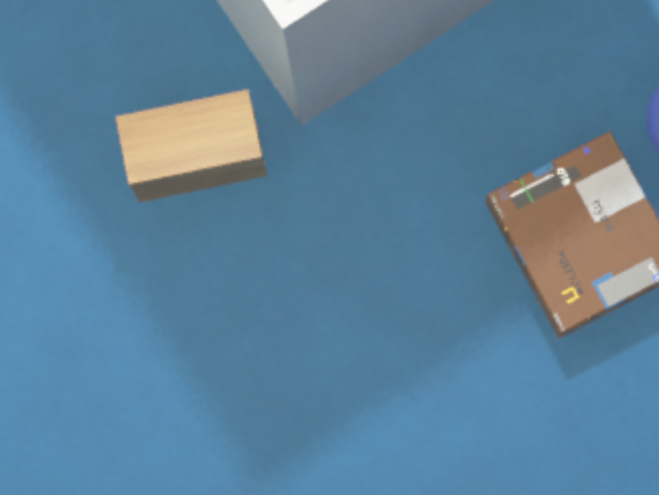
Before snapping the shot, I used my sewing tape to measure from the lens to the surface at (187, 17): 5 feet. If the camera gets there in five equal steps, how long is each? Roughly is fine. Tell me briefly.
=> It works out to 1 foot.
